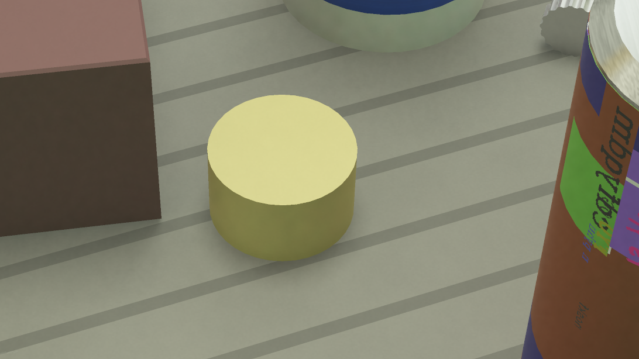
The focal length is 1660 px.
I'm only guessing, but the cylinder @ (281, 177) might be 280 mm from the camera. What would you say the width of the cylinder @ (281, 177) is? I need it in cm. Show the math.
Depth ≈ 42.5 cm
Opposite edges: (208, 178), (355, 178)
Span in pixels = 355 - 208 = 147 px
Real span = depth * span in pixels / focal length = 42.5 * 147 / 1660 = 3.8 cm
